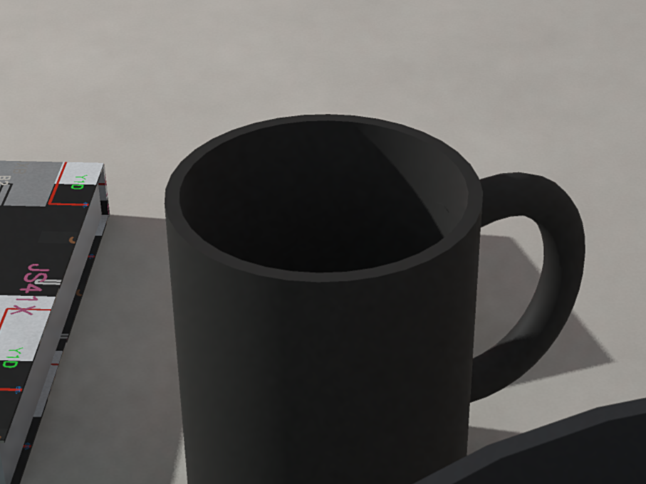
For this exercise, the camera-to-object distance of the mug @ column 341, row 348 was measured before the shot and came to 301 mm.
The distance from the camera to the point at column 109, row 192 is 495 mm.
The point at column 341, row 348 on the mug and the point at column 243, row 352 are 21 mm apart.
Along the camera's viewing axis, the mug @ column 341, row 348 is 301 mm out.
